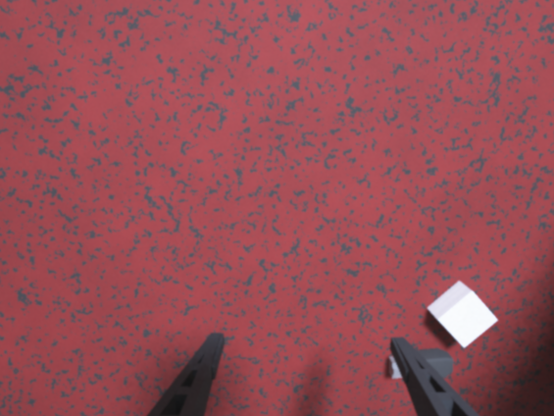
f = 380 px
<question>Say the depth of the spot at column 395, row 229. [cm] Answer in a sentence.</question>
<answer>That's 23.4 cm.</answer>
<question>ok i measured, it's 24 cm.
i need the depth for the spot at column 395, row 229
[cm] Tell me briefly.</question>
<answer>24 cm.</answer>
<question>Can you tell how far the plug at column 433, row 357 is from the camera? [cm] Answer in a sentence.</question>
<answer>That's 25 cm.</answer>
